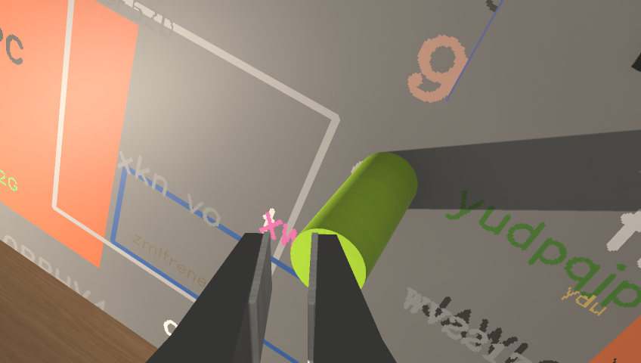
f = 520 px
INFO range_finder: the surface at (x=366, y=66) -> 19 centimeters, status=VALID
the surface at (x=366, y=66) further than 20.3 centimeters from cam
no

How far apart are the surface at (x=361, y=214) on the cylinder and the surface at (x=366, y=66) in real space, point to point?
5.9 centimeters

